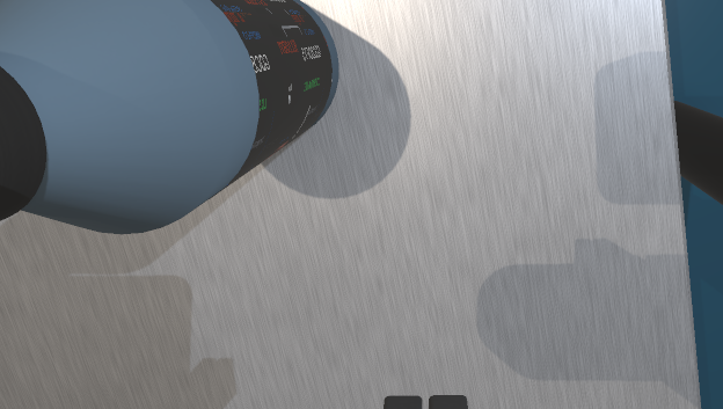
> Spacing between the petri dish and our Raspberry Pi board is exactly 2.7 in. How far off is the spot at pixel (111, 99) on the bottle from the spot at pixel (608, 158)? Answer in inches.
8.1 in
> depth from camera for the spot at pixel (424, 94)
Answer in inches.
10.4 in
